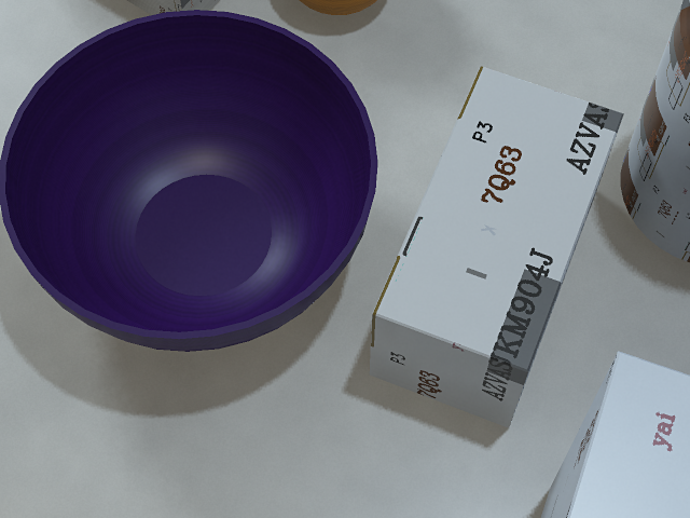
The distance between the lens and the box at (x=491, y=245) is 538 mm.
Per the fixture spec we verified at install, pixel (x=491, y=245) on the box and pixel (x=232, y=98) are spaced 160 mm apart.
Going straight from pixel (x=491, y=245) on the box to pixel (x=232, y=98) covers 160 mm.
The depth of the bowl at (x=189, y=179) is 632 mm.
